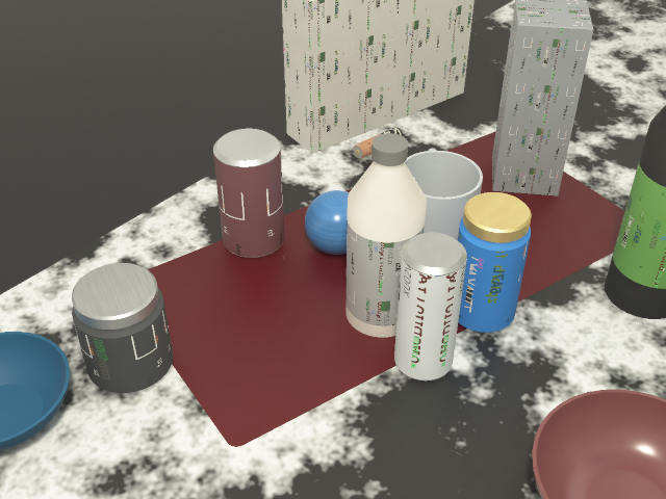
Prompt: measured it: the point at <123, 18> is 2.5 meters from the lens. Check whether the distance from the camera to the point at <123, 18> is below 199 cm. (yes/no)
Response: no

